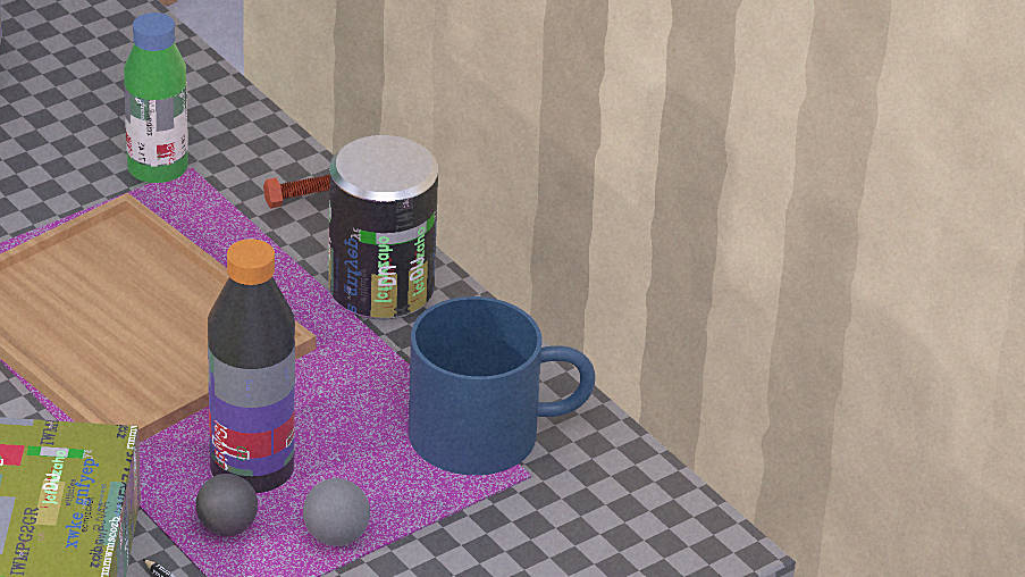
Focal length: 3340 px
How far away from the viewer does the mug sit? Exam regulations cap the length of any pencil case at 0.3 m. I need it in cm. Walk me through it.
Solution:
Actual size ~ 12.4 cm
Endpoints: (410, 384), (593, 389)
Apparent size = sqrt((593 - 410)**2 + (389 - 384)**2) = 183 px
Depth = focal length * actual size / apparent size = 3340 * 12.4 / 183 = 226.3 cm
